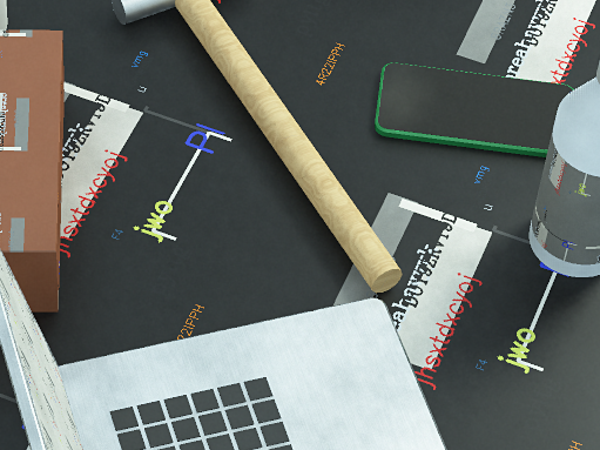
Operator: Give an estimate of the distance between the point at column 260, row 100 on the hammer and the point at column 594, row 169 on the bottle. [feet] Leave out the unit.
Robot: 0.9
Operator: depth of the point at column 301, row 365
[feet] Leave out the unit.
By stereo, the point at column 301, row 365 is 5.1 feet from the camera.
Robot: 5.1
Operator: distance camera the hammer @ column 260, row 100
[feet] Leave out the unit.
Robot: 5.5
